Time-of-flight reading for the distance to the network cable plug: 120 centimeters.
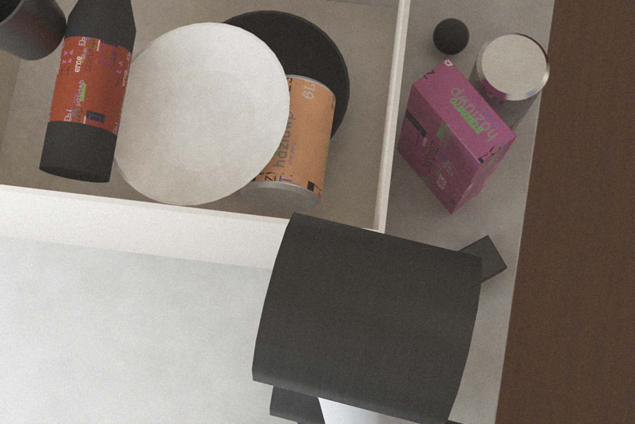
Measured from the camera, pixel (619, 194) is 171 centimeters away.
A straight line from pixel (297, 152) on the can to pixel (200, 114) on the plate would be 10 centimeters long.
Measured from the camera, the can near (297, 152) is 76 centimeters away.
